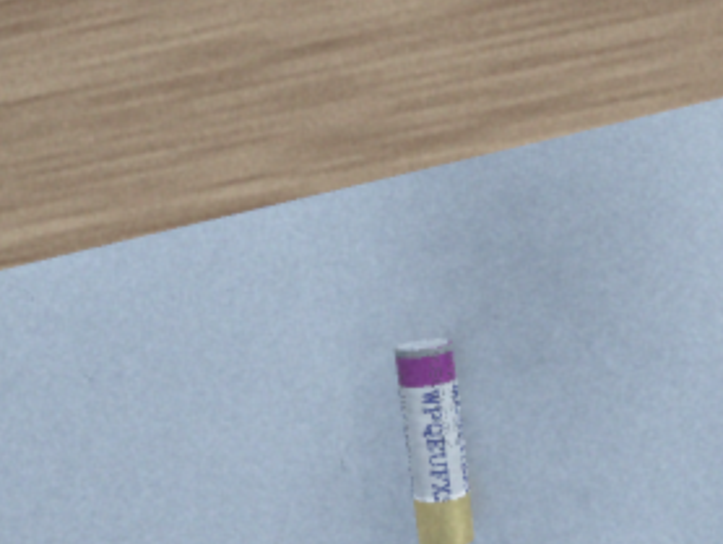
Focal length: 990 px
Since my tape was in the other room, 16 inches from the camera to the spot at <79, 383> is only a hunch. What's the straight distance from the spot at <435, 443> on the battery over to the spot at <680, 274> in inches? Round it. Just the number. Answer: 4
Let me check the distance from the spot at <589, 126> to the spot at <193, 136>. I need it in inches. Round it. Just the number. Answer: 5
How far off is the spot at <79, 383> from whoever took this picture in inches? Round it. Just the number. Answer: 13
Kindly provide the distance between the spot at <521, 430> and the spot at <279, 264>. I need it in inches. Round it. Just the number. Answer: 4
